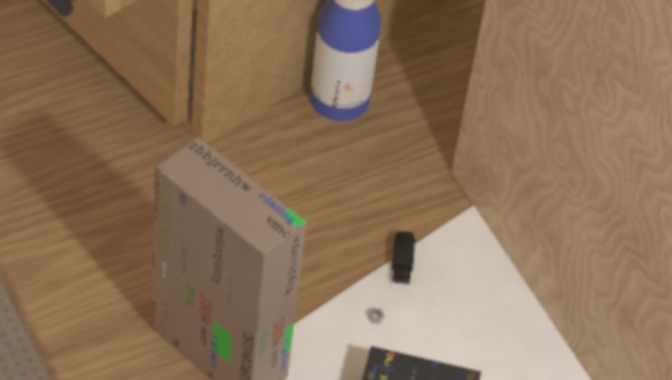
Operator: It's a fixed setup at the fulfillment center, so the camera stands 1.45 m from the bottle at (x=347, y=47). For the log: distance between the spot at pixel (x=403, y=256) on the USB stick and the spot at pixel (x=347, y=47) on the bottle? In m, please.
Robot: The direct distance between the spot at pixel (x=403, y=256) on the USB stick and the spot at pixel (x=347, y=47) on the bottle works out to 0.15 m.
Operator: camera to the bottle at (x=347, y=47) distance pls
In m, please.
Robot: The camera sees the bottle at (x=347, y=47) at a depth of 1.45 m.
